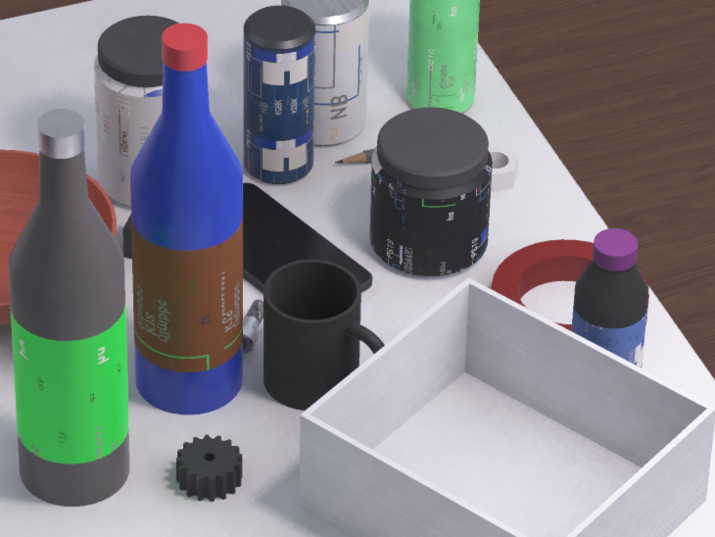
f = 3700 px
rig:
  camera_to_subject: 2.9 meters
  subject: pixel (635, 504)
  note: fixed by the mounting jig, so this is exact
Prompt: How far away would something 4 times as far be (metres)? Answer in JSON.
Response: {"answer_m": 11.6}

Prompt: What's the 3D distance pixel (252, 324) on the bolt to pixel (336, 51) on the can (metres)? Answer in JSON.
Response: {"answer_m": 0.29}

